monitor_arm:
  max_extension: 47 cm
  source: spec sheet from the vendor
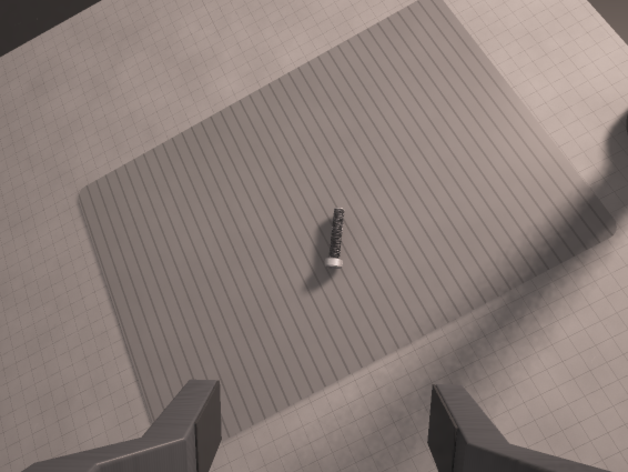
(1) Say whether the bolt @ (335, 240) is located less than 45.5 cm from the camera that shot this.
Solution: yes
